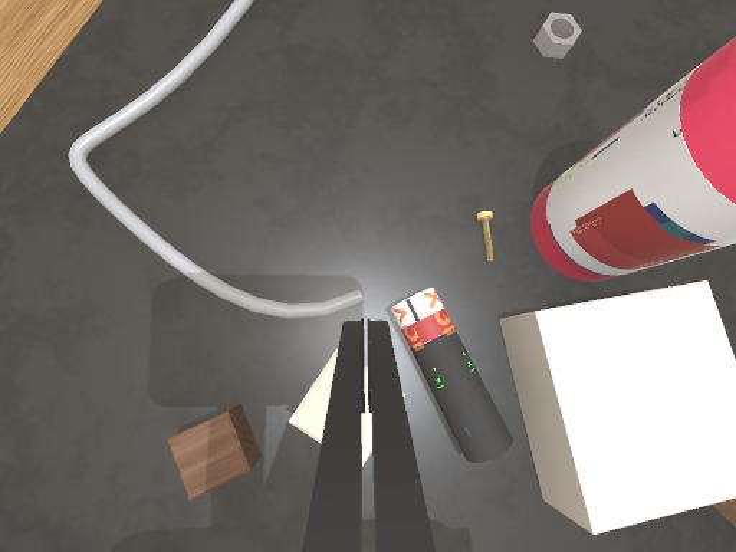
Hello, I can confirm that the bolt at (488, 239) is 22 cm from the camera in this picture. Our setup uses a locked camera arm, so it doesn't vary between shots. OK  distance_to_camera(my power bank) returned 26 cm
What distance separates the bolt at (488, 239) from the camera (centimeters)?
22 cm

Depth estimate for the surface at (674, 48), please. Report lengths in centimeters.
Roughly 26.7 cm

